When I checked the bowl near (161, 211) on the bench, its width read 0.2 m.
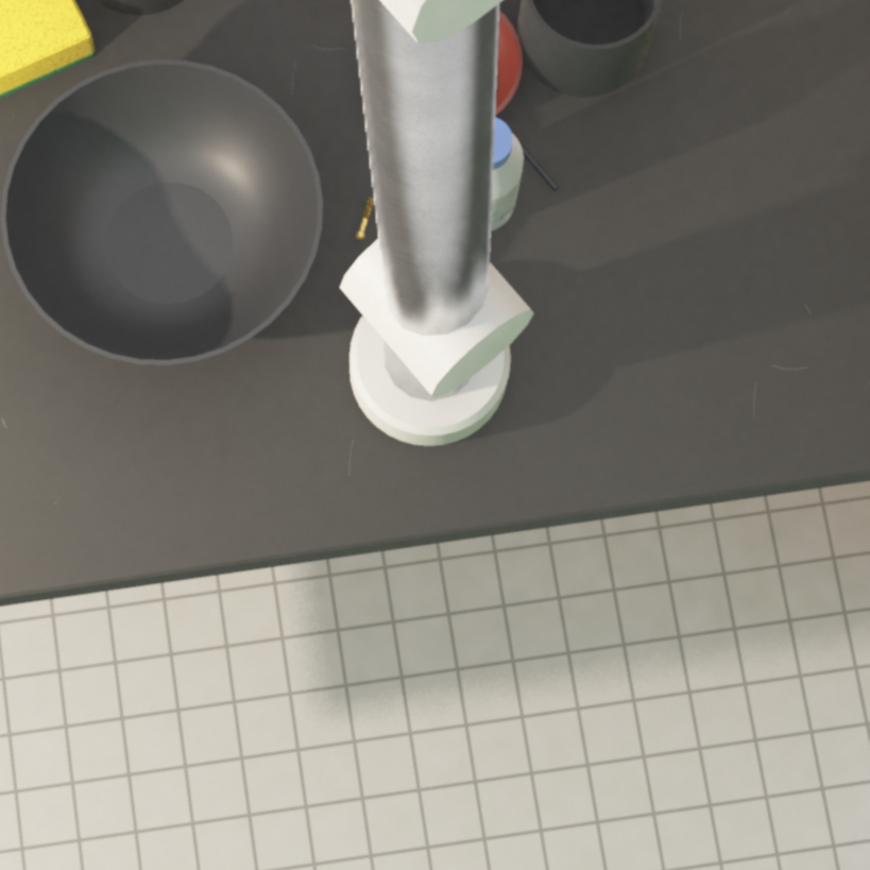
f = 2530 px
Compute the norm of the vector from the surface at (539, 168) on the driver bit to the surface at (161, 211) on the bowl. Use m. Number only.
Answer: 0.25
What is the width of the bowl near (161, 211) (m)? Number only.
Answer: 0.2
